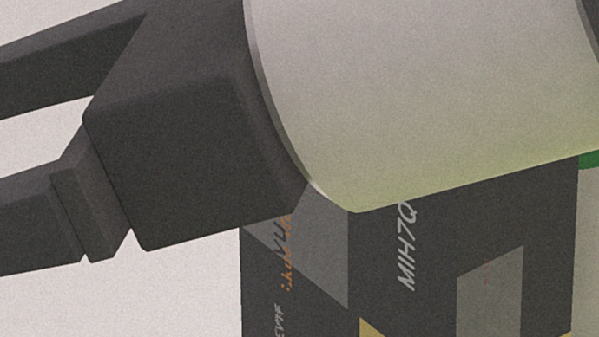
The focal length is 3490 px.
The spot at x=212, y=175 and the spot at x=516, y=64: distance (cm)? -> 6.5 centimeters
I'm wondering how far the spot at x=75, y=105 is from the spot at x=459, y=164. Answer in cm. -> 157.4 centimeters
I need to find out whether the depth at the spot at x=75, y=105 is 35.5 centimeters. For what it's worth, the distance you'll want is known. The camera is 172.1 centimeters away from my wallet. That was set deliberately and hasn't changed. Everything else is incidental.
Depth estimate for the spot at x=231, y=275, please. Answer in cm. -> 210.1 centimeters
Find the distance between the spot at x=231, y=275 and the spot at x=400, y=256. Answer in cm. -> 126.5 centimeters
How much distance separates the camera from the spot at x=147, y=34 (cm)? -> 71.3 centimeters
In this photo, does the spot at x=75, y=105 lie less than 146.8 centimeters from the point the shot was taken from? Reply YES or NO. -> NO
